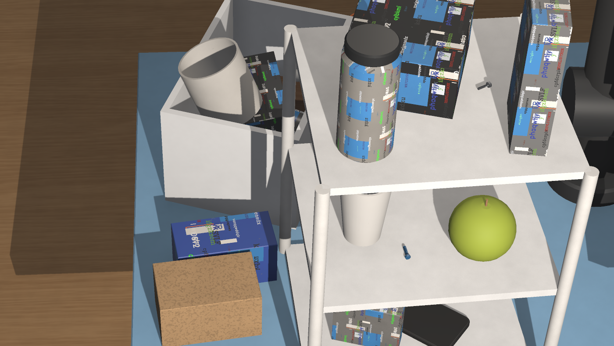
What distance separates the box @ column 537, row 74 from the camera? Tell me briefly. Maybe 4.6 feet.
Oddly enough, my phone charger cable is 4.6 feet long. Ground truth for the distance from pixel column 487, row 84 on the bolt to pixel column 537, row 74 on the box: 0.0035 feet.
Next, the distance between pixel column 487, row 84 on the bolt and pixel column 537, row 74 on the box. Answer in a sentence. About 0.5 feet, going by the photo. Is 0.0035 feet a typo?
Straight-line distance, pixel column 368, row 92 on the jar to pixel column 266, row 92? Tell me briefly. Close to 1.9 feet.
